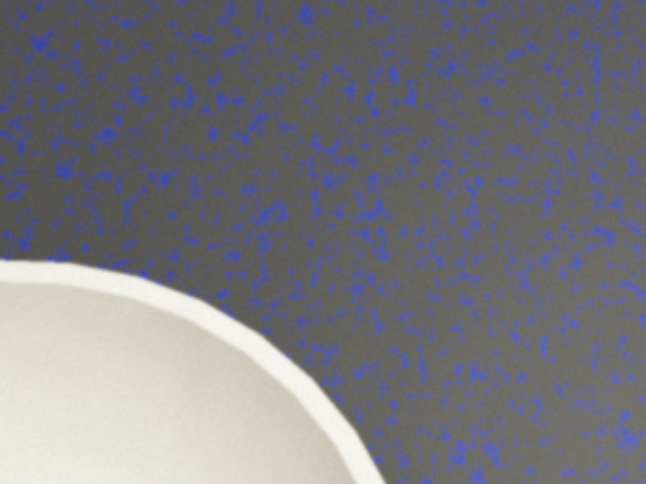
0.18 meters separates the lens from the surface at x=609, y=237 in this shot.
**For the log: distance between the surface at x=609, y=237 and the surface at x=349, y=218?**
0.043 meters

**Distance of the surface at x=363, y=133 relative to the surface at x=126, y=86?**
0.041 meters

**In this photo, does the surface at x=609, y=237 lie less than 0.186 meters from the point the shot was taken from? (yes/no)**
yes

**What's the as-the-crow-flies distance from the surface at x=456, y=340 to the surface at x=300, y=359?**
0.024 meters

